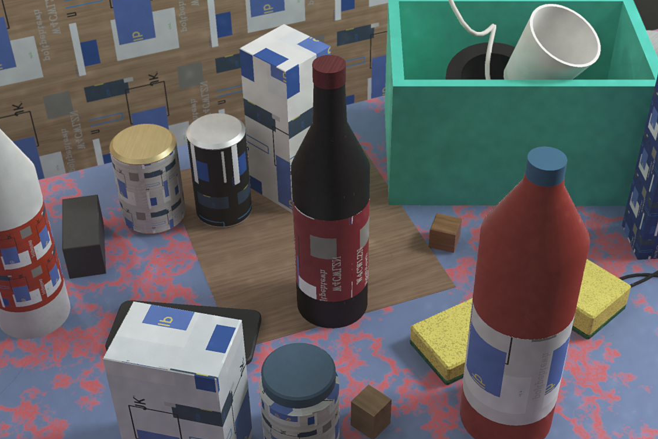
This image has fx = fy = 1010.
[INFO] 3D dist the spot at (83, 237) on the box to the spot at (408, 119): 38.1 cm
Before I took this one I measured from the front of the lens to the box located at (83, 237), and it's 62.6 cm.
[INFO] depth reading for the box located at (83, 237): 62.6 cm
